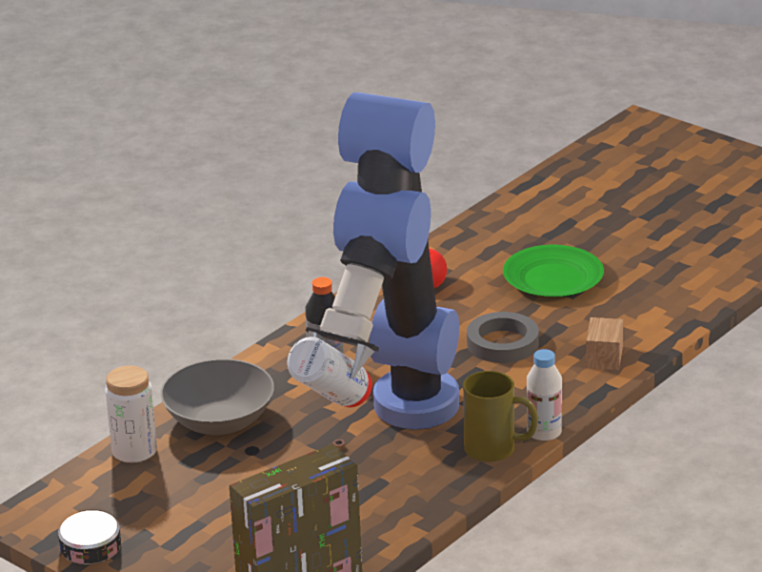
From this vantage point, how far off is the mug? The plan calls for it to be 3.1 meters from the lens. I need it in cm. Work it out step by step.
True span ≈ 10.6 cm
Endpoints: (464, 416), (537, 415)
Span in pixels = √((537 - 464)² + (416 - 415)²) = 73 px
Focal length ≈ 2490 px
Distance from the camera = focal length × true span / span in pixels = 2490 × 10.6 / 73 = 361.6 cm
